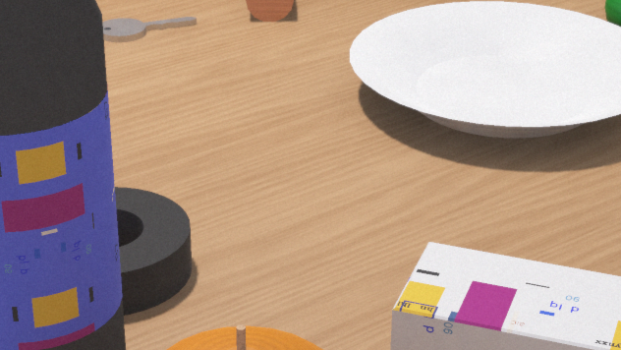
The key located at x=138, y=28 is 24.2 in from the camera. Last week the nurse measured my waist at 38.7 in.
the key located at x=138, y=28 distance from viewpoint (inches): 24.2
